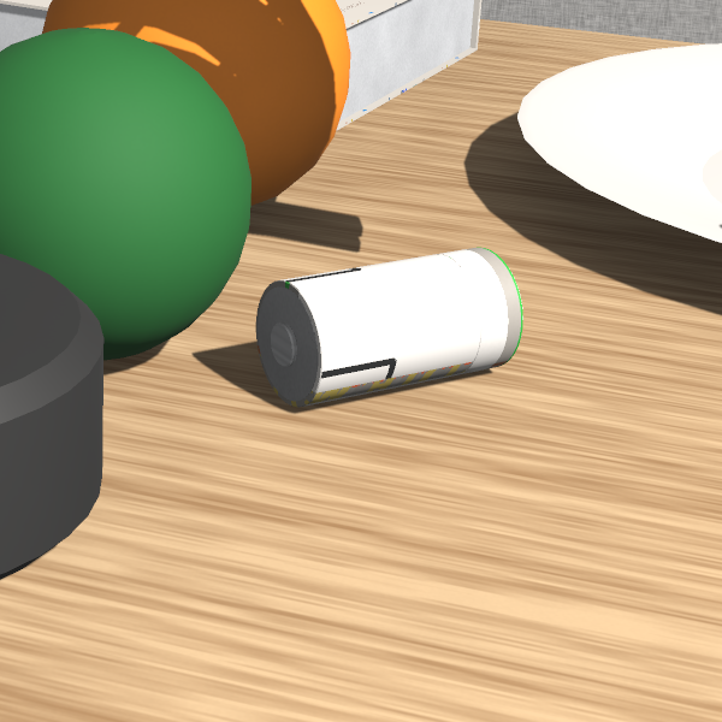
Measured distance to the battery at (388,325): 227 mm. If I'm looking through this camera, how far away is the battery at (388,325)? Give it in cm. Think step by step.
Distance = 22.7 cm (given)
Answer: 22.7 cm
